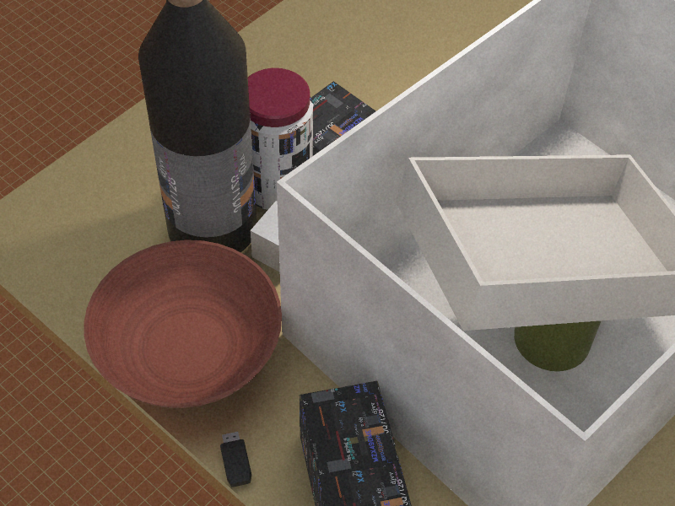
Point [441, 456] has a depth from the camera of 918 millimetres.
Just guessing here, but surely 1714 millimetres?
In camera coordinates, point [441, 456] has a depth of 918 millimetres.
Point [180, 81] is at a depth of 886 millimetres.
